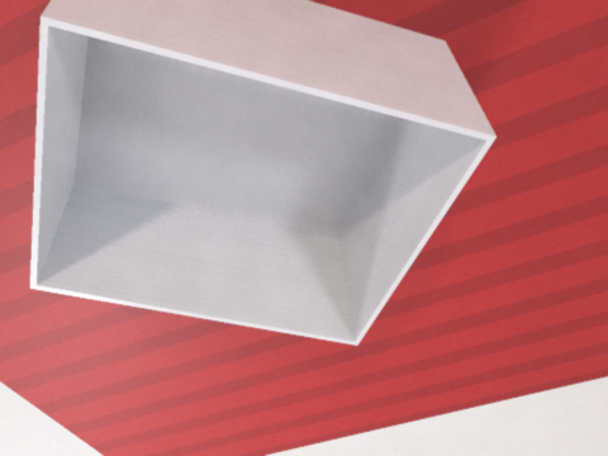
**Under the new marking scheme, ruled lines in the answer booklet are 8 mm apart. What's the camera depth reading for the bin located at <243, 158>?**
266 mm

